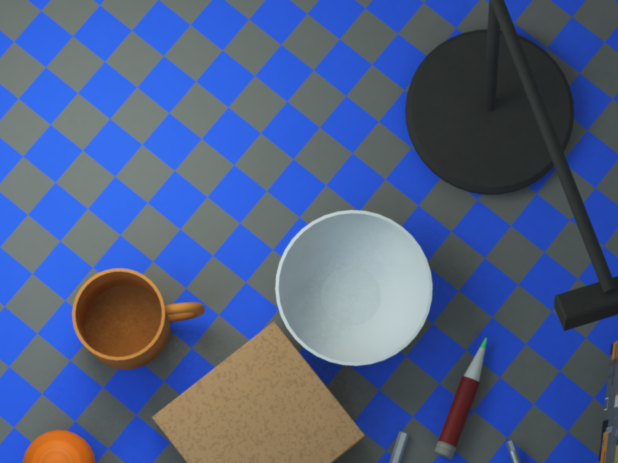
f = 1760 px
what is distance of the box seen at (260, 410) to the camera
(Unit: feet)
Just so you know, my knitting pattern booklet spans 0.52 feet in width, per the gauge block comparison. 5.4 feet
